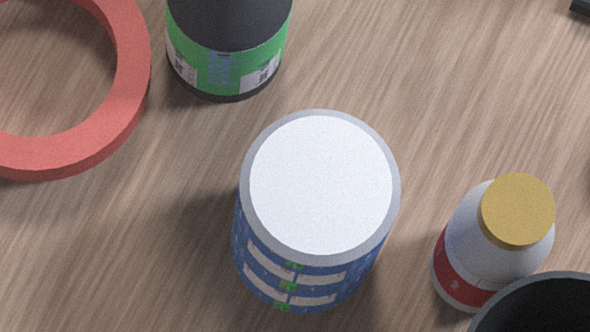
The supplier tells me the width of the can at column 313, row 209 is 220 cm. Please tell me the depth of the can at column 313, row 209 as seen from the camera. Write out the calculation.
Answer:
220 cm can't be right, so I'll go by the picture.
Actual size ≈ 6.4 cm
Edges: (236, 199), (392, 223)
Size in pixels = √((392 - 236)² + (223 - 199)²) = 158 px
Focal length ≈ 2220 px
Distance = focal length × actual size / size in pixels = 2220 × 6.4 / 158 = 89.9 cm
